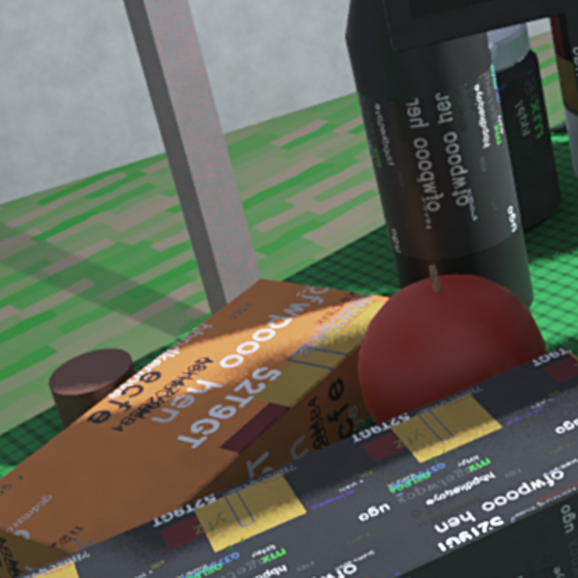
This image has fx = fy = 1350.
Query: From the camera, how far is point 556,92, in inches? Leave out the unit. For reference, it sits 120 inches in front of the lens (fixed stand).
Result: 120
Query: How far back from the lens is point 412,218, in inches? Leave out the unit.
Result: 22.1
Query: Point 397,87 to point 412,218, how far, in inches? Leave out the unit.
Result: 2.3
